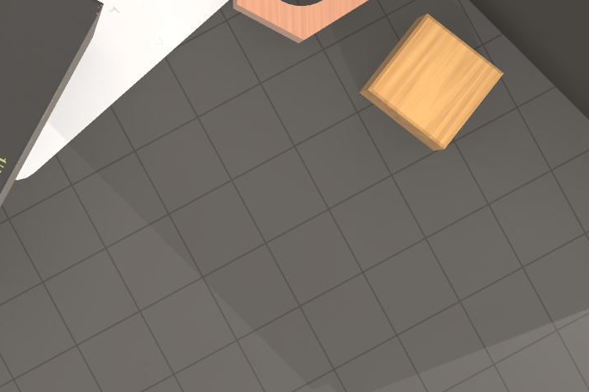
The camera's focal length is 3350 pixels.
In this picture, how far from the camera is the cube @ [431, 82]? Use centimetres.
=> 97.3 cm
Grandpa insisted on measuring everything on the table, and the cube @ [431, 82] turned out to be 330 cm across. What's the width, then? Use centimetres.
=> That 330 cm doesn't fit this picture. I'd estimate 3 cm.
